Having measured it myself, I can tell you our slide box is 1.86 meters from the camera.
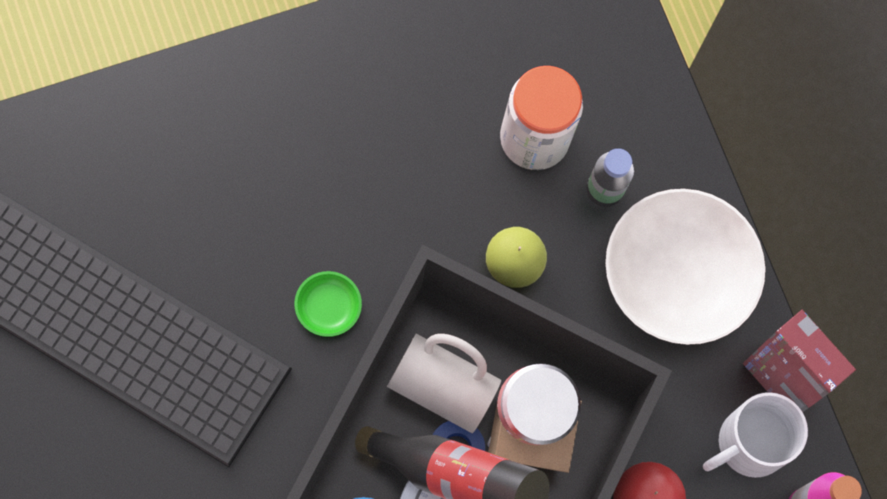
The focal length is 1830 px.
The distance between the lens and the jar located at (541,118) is 2.01 meters.
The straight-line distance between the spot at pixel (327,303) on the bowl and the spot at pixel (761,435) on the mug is 0.51 meters.
